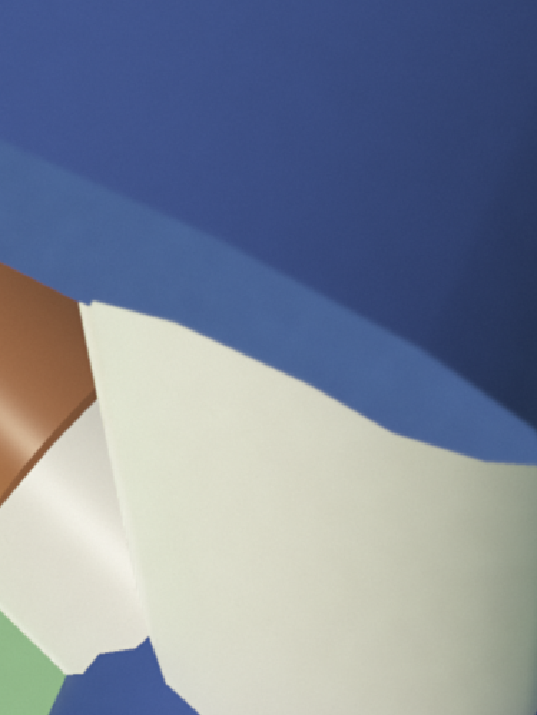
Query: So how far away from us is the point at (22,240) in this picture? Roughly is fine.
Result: 0.26m
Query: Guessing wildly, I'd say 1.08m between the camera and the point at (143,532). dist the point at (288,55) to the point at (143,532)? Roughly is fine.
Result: 0.15m
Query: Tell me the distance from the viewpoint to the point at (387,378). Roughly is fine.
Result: 0.23m
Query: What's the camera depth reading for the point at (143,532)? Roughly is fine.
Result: 0.33m
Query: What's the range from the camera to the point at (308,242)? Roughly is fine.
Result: 0.19m
